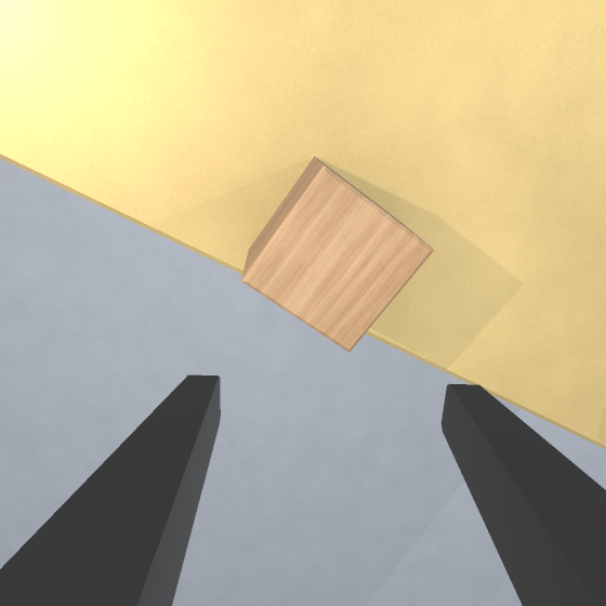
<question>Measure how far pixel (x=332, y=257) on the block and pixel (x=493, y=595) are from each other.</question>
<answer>~131.2cm</answer>
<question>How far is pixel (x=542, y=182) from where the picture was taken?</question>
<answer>~15.9cm</answer>
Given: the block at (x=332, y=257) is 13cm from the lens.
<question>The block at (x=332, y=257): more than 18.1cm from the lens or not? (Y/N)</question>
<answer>N</answer>
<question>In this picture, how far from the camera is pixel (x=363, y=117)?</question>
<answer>~15.3cm</answer>
